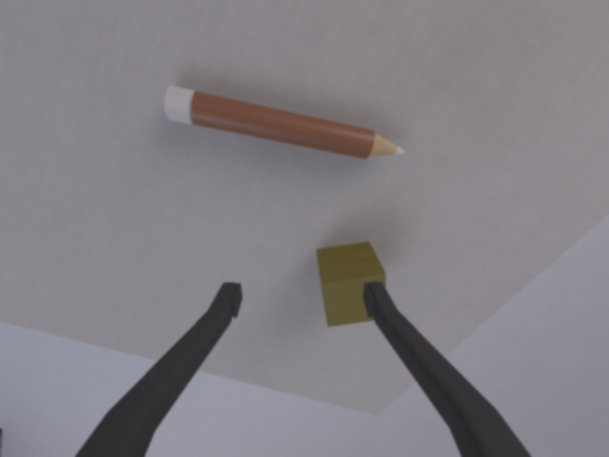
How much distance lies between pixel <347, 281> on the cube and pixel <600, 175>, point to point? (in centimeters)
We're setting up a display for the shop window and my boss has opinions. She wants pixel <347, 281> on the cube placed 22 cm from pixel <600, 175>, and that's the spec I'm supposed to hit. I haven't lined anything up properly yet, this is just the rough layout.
~20 cm.
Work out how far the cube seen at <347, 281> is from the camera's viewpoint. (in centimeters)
~17 cm.
